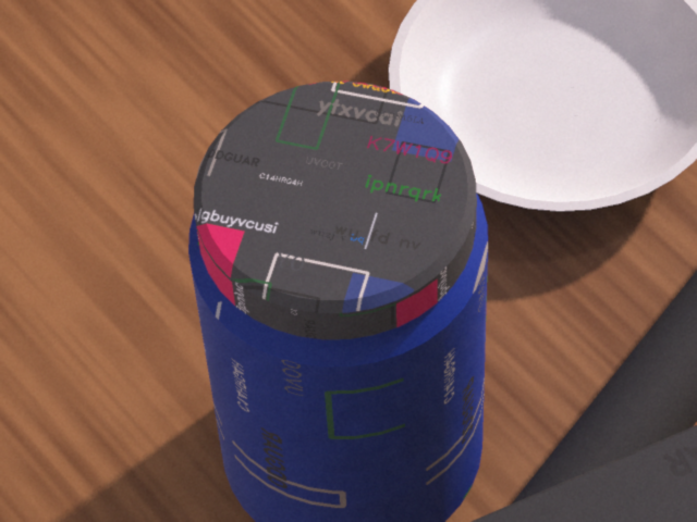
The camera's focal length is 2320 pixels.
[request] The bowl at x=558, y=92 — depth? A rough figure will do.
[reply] around 0.68m
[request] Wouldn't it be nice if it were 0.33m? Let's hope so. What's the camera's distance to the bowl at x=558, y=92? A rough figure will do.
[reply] around 0.68m
